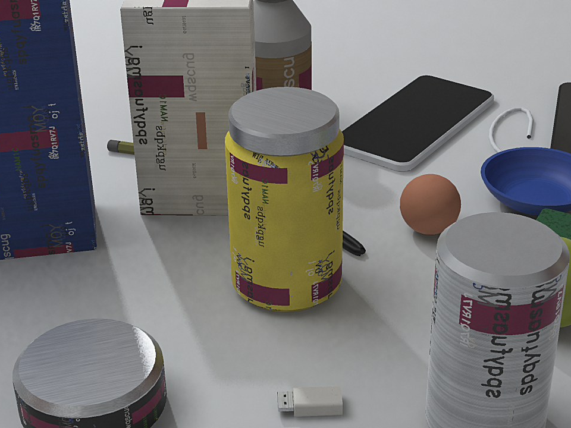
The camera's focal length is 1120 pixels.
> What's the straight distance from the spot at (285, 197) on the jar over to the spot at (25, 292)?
199 millimeters
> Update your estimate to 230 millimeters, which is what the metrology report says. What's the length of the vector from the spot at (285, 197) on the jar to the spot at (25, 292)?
230 millimeters
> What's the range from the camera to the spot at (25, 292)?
860 millimeters
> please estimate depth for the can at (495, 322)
640 millimeters
